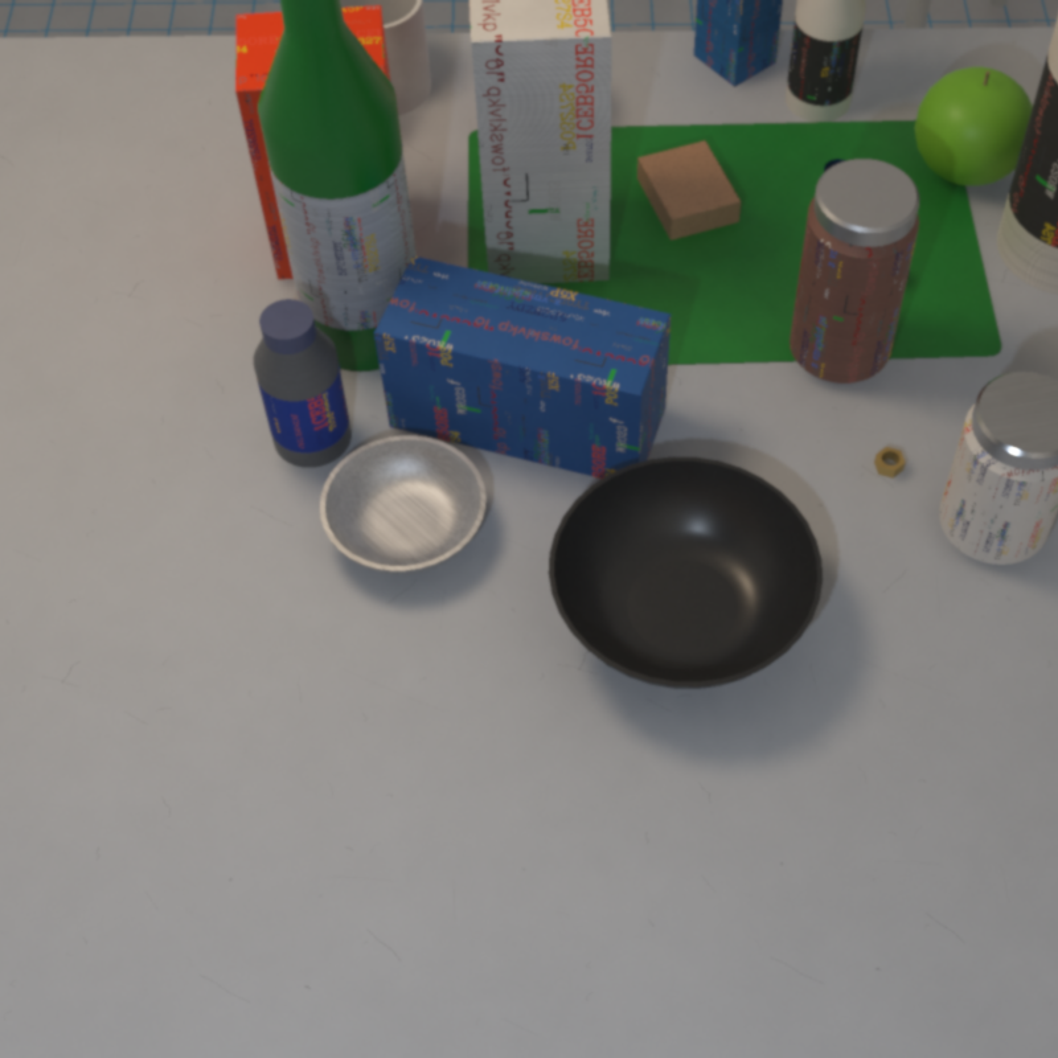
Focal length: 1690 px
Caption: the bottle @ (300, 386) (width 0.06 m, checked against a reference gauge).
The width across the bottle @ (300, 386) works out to 0.06 m.
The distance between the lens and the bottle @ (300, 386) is 1.24 m.
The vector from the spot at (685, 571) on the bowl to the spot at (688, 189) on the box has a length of 0.38 m.
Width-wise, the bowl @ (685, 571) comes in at 0.2 m.
